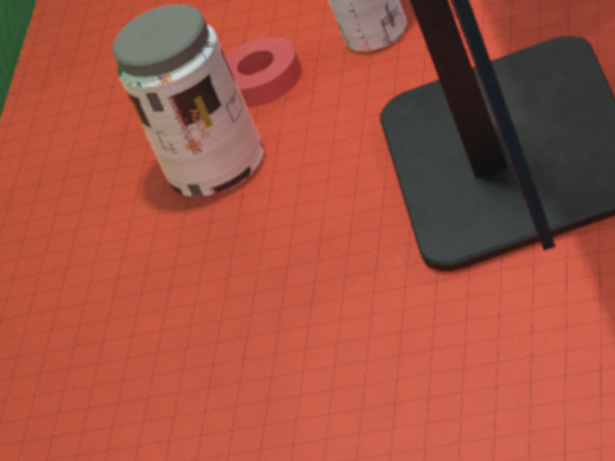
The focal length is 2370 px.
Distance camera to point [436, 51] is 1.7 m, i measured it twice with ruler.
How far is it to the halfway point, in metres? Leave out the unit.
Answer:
0.85
